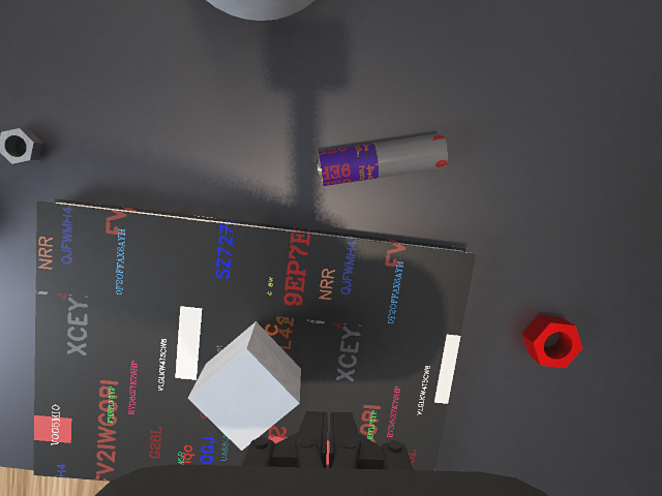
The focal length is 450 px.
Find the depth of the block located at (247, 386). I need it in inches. Approx. 8.1 inches.
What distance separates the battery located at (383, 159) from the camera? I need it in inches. Approx. 8.8 inches.
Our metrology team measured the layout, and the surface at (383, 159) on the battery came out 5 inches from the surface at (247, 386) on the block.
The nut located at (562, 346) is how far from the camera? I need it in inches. Approx. 10.2 inches.
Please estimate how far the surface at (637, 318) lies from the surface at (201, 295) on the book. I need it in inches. Approx. 9.9 inches.
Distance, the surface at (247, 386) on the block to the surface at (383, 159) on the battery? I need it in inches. 5 inches.
